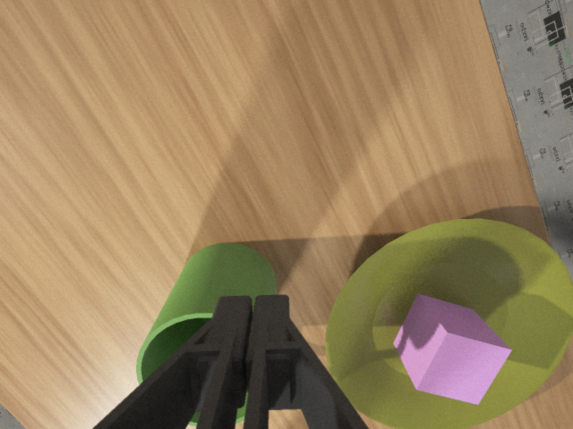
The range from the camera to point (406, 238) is 27.9 cm.
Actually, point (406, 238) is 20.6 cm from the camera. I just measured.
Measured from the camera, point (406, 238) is 20.6 cm away.
